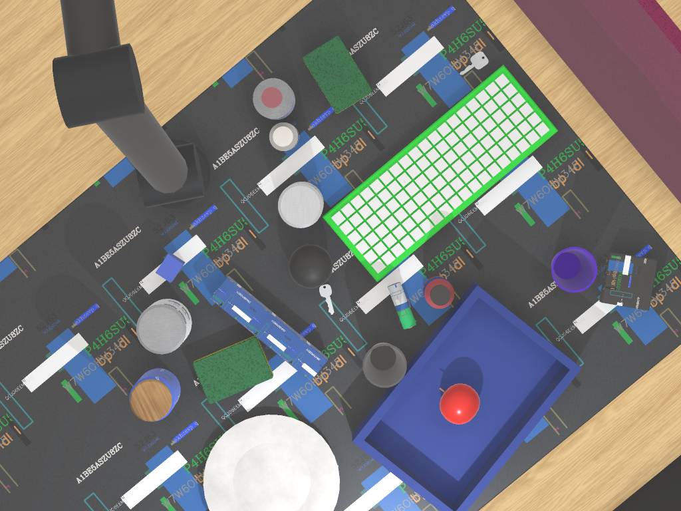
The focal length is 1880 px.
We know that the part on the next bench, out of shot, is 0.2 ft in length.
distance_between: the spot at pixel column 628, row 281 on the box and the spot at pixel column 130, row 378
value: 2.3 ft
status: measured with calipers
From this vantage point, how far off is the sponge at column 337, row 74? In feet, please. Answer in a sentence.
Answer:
The depth of the sponge at column 337, row 74 is 8.4 ft.
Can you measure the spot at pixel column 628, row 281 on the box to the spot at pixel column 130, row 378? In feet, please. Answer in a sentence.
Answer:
The straight-line distance between the spot at pixel column 628, row 281 on the box and the spot at pixel column 130, row 378 is 2.3 ft.
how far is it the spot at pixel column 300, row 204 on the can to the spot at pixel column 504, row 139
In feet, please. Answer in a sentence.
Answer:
The 3D distance between the spot at pixel column 300, row 204 on the can and the spot at pixel column 504, row 139 comes to 1 ft.
